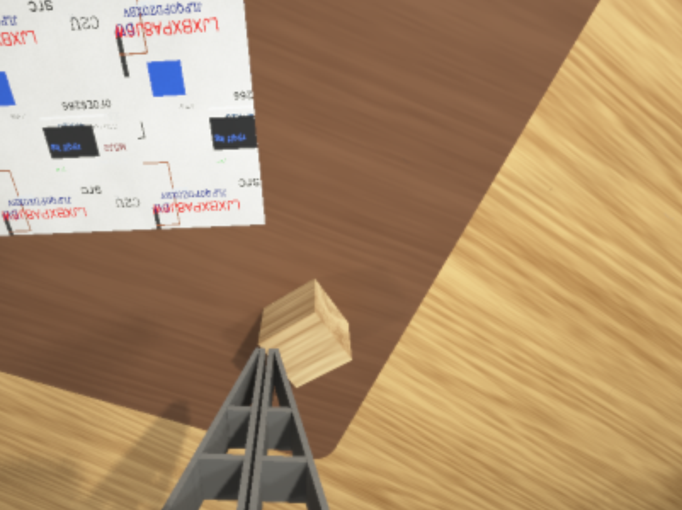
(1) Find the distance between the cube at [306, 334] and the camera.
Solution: About 21.2 centimetres
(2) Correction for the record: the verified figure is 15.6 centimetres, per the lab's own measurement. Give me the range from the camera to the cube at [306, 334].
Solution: 15.6 centimetres
